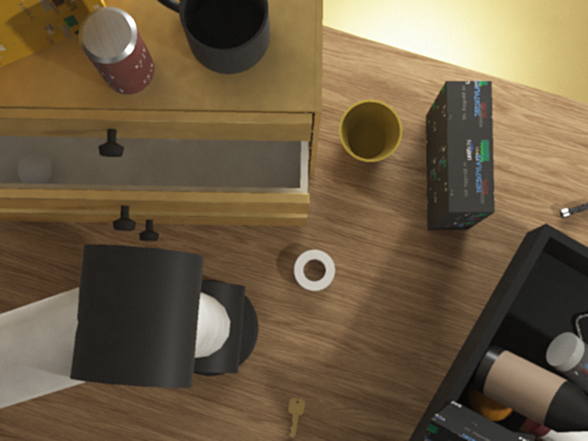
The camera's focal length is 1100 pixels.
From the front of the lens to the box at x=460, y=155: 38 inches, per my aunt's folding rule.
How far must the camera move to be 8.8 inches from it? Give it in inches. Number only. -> 29.2
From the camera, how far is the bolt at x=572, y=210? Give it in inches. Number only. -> 43.5
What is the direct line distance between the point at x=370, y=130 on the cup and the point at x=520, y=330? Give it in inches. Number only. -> 9.9
